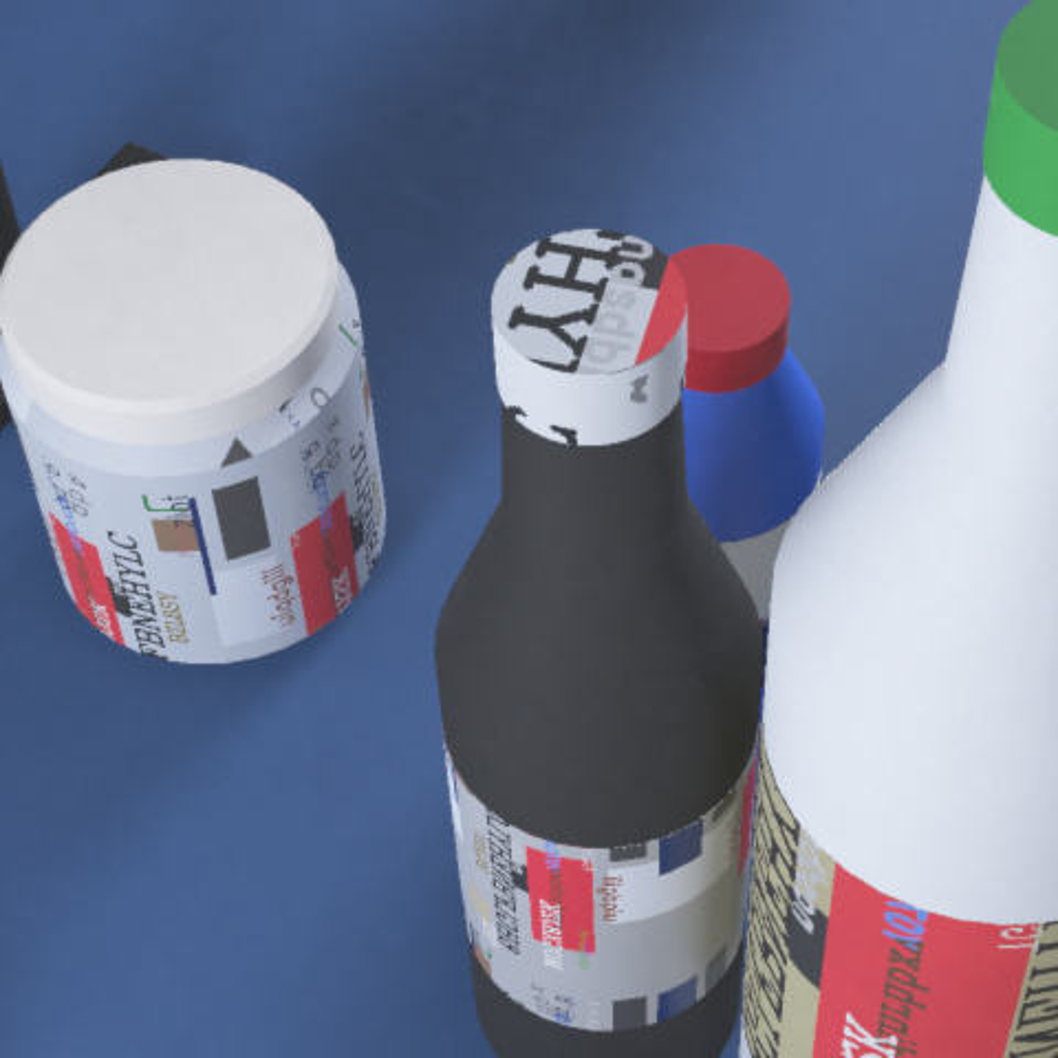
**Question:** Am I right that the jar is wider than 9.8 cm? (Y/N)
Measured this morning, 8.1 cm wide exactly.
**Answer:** N

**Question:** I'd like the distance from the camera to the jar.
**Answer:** 54.4 cm

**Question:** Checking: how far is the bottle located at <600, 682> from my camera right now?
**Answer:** 42.2 cm

